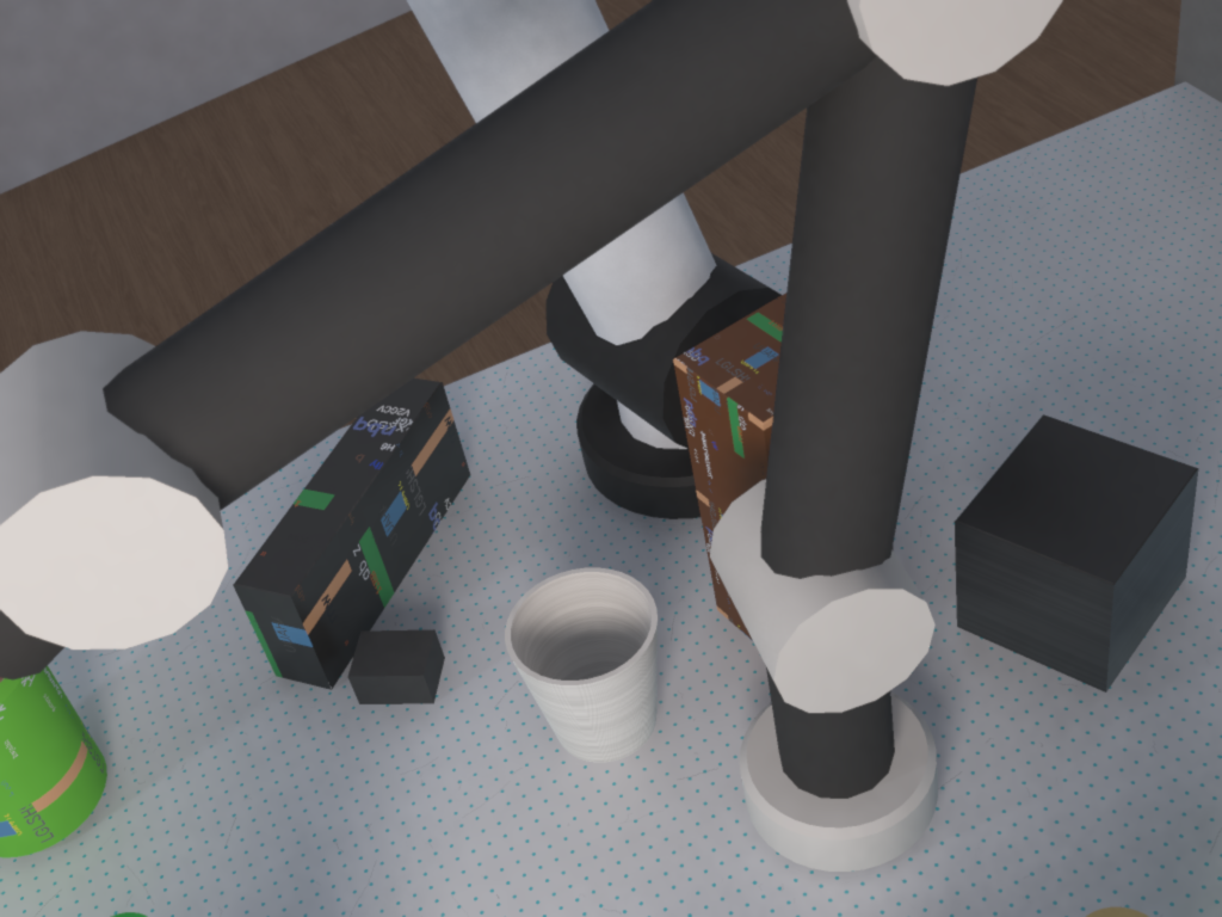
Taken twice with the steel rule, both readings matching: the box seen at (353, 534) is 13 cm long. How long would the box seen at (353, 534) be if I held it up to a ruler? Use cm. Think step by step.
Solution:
Actual size ≈ 13.0 cm (given)
No estimate is needed, so the answer is 13.0 cm.
